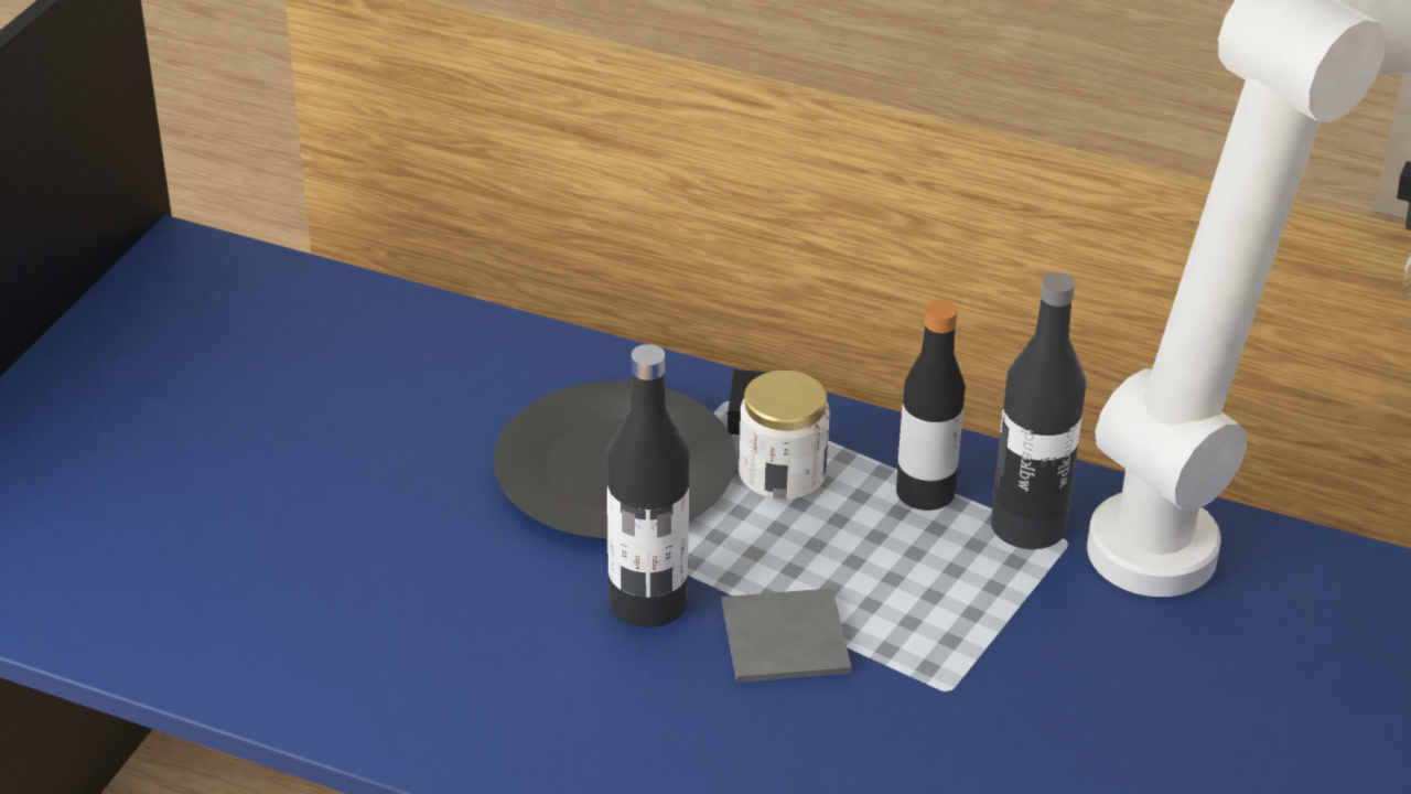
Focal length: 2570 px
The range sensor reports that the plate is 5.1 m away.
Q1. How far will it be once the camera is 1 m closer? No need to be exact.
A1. 4.1 m

